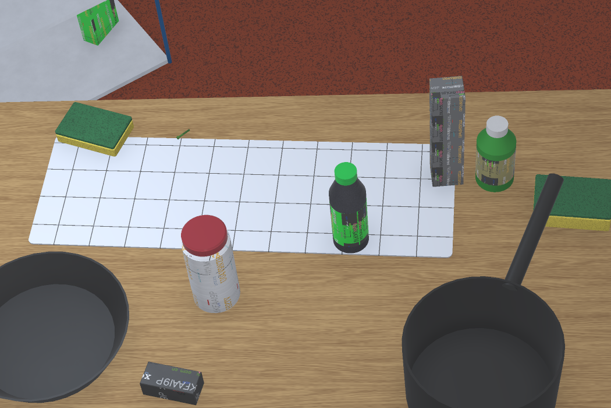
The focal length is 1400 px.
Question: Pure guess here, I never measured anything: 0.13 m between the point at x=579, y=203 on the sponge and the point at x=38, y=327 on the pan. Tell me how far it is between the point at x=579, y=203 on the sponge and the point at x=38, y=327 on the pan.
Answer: The 3D distance between the point at x=579, y=203 on the sponge and the point at x=38, y=327 on the pan comes to 0.77 m.

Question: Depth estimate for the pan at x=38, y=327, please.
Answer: Relative to the camera, the pan at x=38, y=327 sits at a depth of 1.93 m.

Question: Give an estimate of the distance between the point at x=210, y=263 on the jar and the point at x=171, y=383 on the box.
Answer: The 3D distance between the point at x=210, y=263 on the jar and the point at x=171, y=383 on the box comes to 0.16 m.

